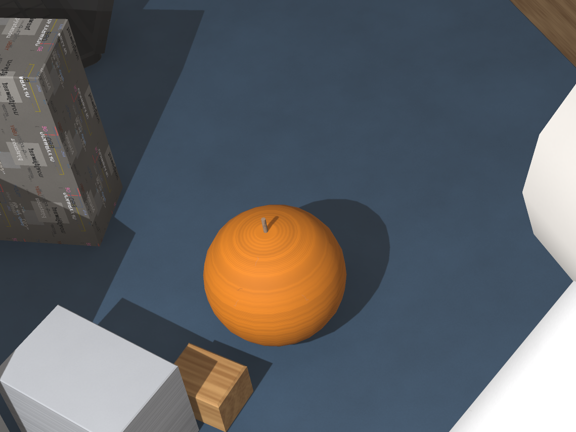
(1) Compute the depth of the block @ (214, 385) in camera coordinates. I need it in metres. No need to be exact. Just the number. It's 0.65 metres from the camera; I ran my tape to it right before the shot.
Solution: 0.65
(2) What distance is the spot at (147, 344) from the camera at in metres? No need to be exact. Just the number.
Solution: 0.71
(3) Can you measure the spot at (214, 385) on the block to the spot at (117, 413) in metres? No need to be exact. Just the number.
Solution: 0.07
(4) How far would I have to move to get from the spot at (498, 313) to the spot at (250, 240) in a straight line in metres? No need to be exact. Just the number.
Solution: 0.16
